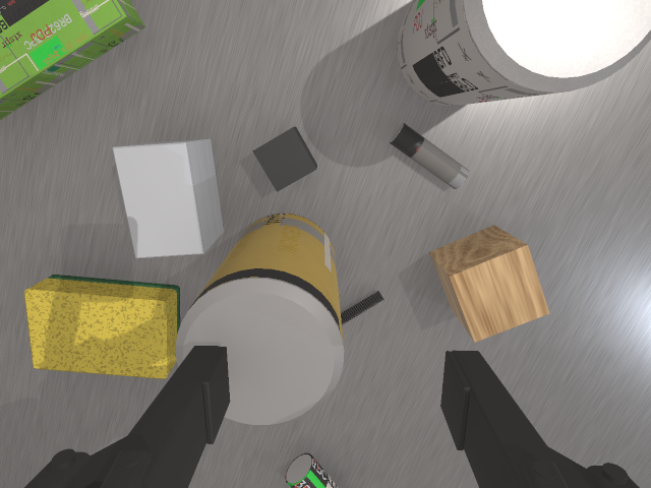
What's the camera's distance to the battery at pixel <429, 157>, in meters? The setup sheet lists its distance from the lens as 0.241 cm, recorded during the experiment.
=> It looks closer to 0.241 metres, so I'd double-check that 0.241 cm.
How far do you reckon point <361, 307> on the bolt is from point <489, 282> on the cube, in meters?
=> 0.084 metres
